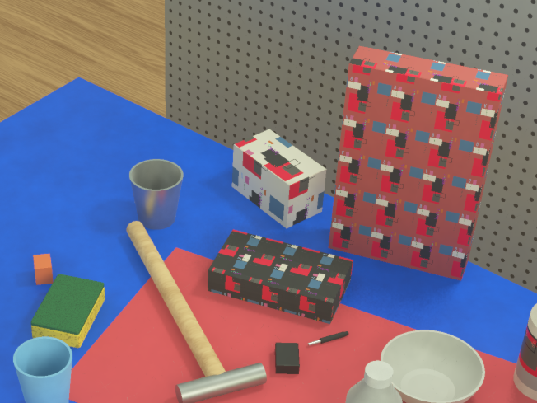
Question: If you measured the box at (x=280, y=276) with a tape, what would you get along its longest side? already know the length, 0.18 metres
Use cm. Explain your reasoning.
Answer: Actual size ~ 18.0 cm (given)
No estimate is needed, so the answer is 18.0 cm.
